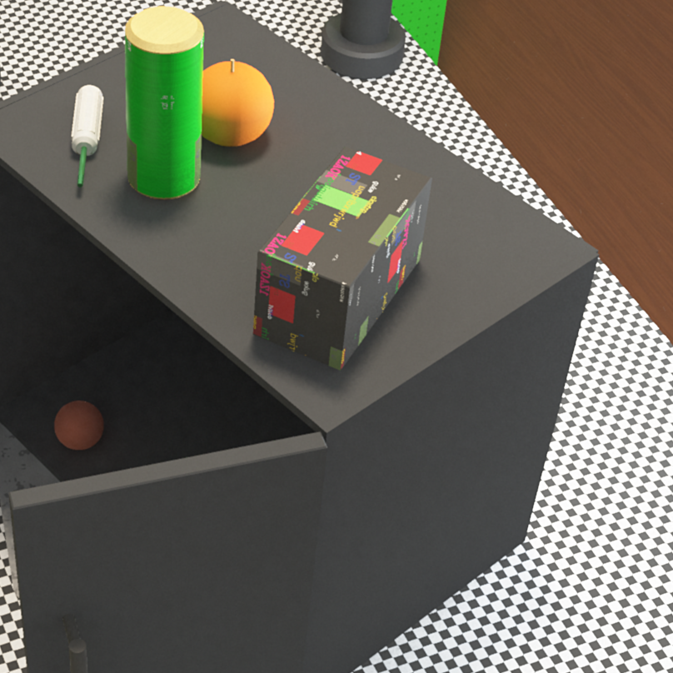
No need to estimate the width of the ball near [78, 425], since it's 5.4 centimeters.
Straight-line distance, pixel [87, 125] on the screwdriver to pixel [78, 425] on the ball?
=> 39.2 centimeters.
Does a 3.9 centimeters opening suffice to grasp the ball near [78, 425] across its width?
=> No.
